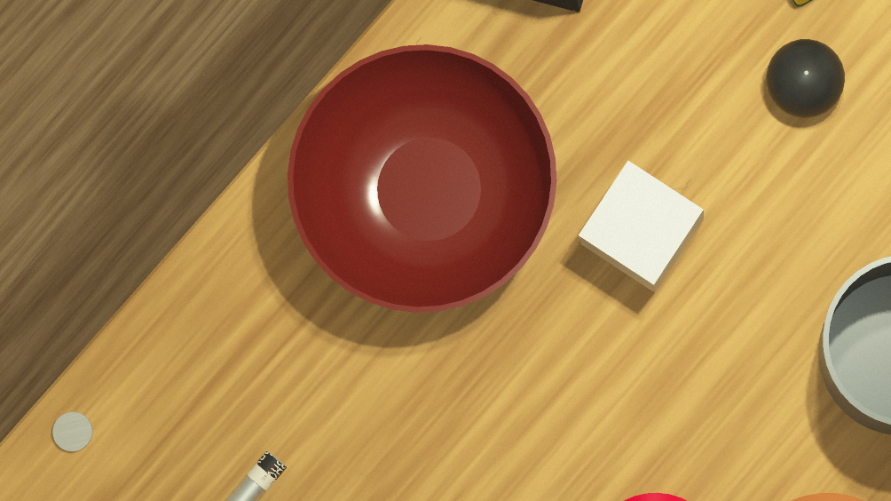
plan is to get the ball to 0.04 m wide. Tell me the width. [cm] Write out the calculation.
Distance from the camera ~ 204.3 cm
Opposite edges: (766, 78), (844, 78)
Span in the image = 844 - 766 = 78 px
Focal length ~ 3800 px
True span = distance from the camera * span in the image / focal length = 204.3 * 78 / 3800 = 4.2 cm
